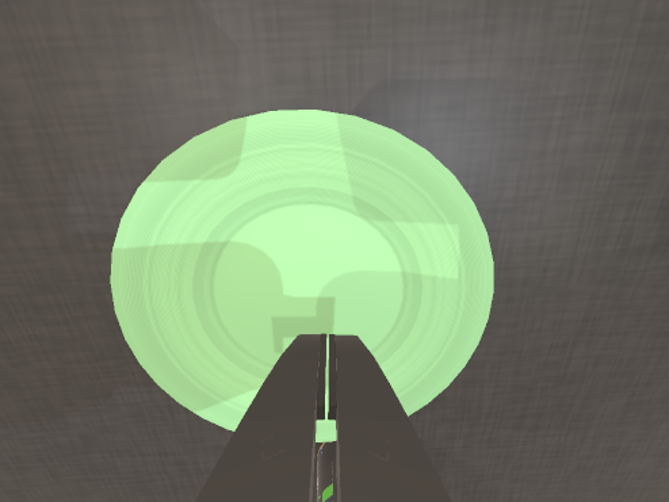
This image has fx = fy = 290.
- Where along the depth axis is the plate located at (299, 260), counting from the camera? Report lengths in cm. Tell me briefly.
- The plate located at (299, 260) sits 12.3 cm from the camera.
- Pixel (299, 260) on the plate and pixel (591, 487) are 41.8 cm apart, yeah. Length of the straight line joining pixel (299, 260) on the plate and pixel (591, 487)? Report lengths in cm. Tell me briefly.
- Measured point to point, pixel (299, 260) on the plate and pixel (591, 487) are 41.8 cm apart.
